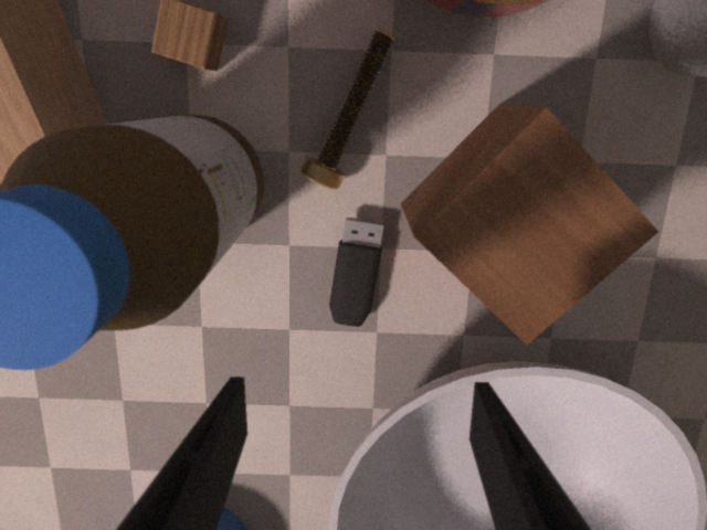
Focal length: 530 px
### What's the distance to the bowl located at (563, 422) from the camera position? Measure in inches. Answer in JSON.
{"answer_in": 8.7}

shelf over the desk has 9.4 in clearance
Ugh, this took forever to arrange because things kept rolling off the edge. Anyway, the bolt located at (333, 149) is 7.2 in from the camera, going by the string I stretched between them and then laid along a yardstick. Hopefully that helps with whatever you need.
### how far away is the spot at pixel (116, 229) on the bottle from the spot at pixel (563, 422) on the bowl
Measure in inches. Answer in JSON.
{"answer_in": 7.6}

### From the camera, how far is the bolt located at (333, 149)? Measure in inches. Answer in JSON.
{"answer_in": 7.2}

